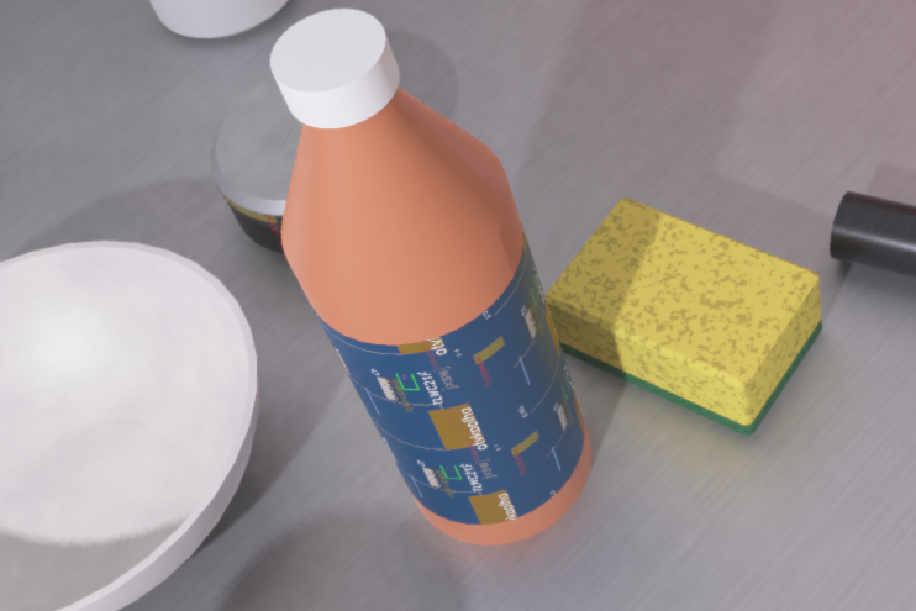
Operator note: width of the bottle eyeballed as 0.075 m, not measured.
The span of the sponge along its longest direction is 0.091 m.
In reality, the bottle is 0.064 m wide.
